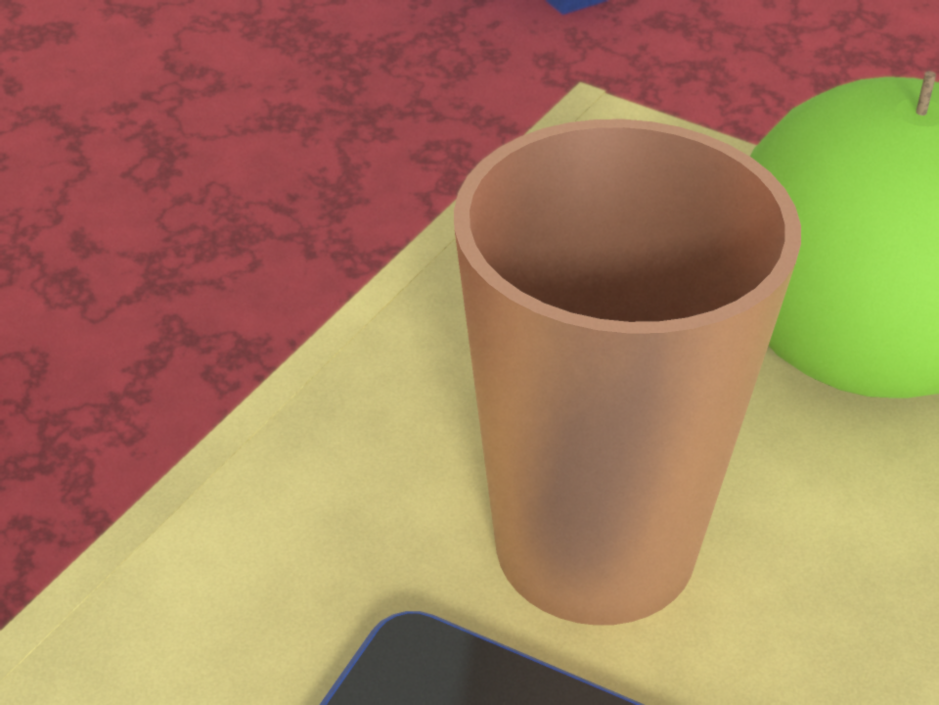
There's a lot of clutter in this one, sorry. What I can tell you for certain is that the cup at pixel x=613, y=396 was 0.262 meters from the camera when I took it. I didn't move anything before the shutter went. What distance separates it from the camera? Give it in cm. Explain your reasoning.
Distance from the camera = 26.2 cm (given)
There's nothing to calculate: the depth is 26.2 cm.
